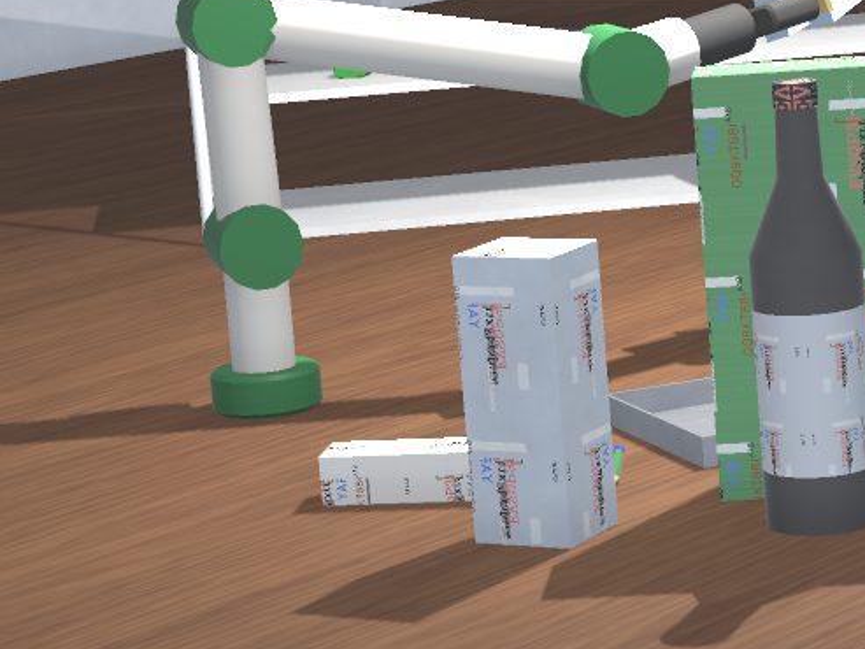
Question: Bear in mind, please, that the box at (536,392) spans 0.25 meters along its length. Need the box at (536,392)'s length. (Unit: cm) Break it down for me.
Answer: True size = 25.0 cm (from the question)
Answer: 25.0 cm
